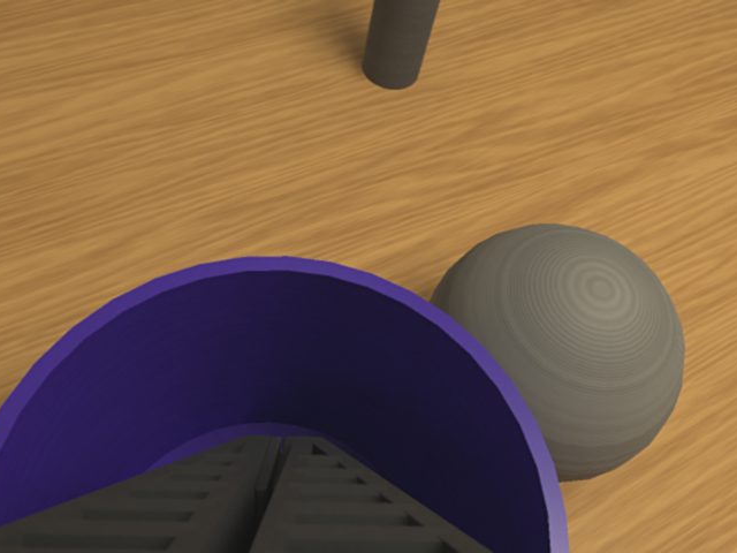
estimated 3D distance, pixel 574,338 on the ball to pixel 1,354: 15.3 centimeters
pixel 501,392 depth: 12.4 centimeters
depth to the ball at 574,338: 15.7 centimeters
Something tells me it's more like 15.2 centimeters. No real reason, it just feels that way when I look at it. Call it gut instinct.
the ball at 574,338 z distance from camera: 15.7 centimeters
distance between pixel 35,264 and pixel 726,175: 25 centimeters
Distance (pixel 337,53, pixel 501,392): 19.4 centimeters
